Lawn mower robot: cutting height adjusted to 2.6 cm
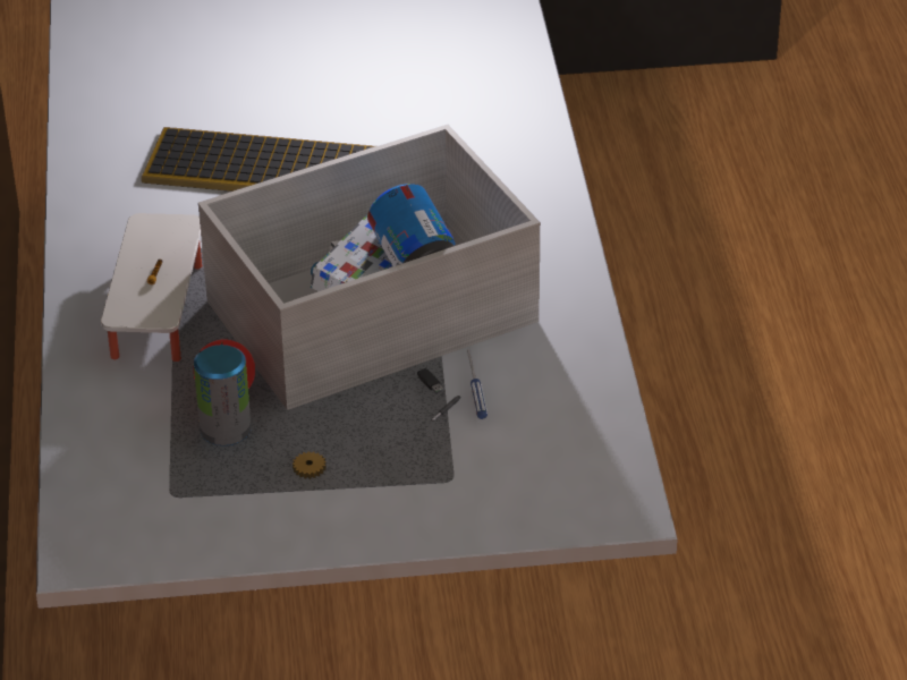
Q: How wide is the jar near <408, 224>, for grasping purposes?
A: ~8 cm
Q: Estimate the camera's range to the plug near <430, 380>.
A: ~333 cm
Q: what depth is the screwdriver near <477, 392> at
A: ~330 cm
